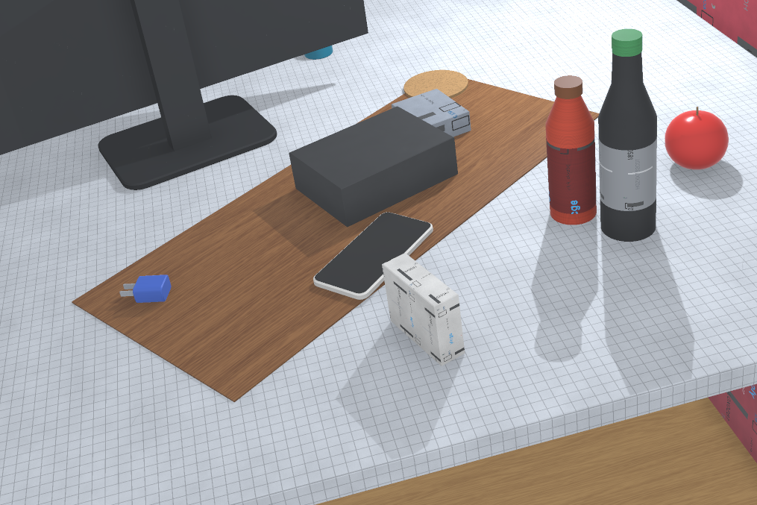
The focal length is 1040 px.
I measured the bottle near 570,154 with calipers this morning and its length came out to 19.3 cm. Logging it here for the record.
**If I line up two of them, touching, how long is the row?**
38.6 cm

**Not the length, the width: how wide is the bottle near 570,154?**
roughly 5.8 cm

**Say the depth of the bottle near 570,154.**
roughly 125.4 cm

